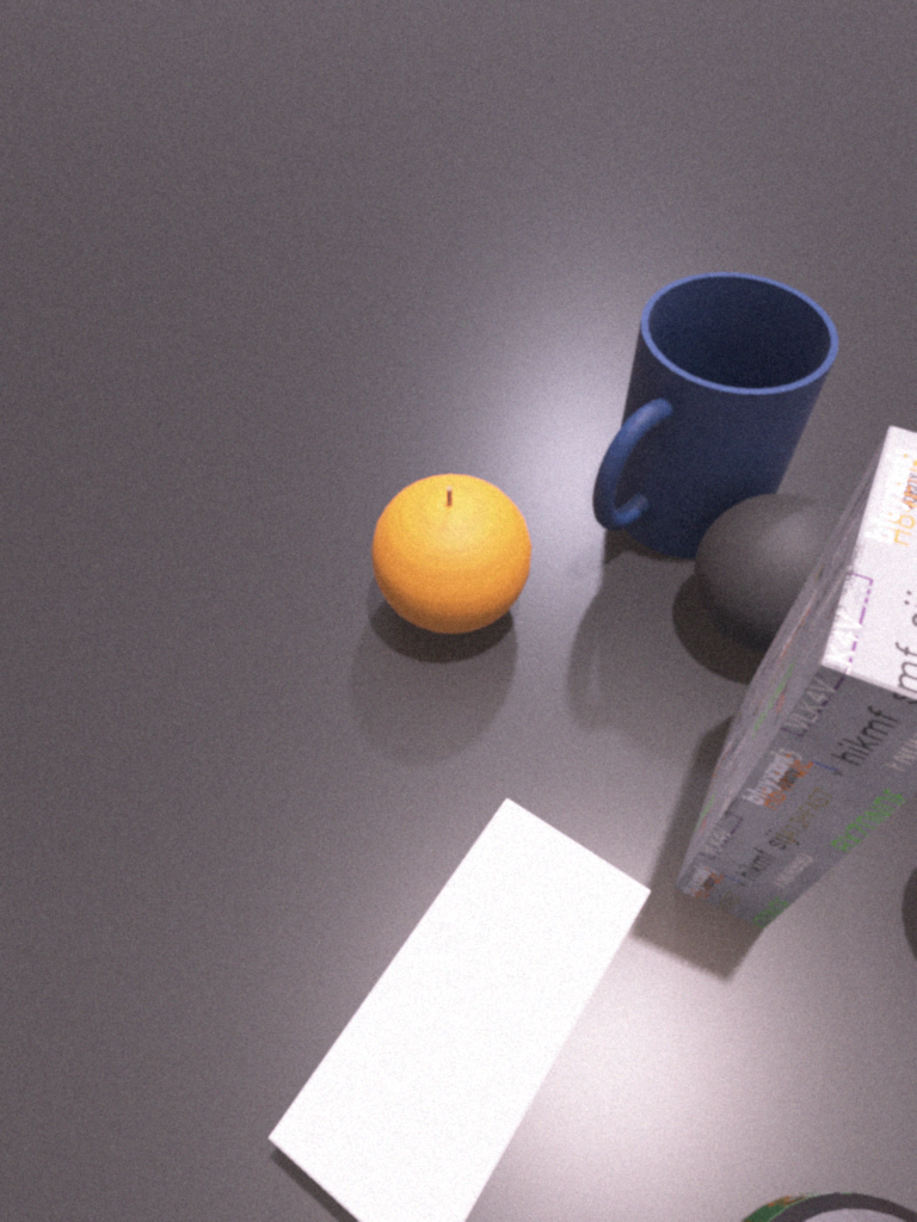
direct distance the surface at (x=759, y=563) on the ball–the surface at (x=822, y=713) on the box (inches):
6
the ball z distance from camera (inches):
13.6
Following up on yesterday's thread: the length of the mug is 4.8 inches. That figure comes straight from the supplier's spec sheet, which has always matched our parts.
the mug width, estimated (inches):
2.9
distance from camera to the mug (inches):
12.7
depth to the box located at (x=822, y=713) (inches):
7.3
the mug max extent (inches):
4.8
